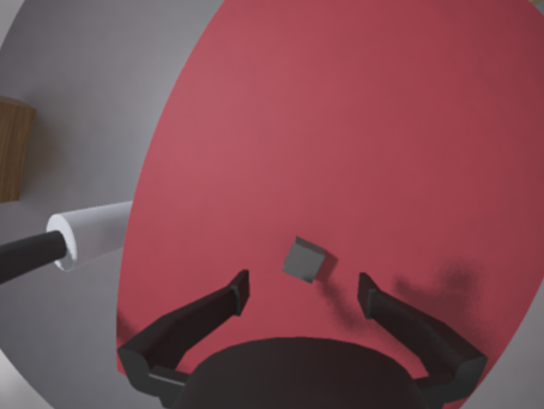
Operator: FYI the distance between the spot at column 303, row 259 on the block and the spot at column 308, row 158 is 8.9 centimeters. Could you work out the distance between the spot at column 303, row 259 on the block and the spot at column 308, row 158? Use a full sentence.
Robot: Measured in 3D, the distance from the spot at column 303, row 259 on the block to the spot at column 308, row 158 is 8.9 centimeters.
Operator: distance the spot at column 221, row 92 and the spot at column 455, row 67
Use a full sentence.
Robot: Measured point to point, the spot at column 221, row 92 and the spot at column 455, row 67 are 25.1 centimeters apart.
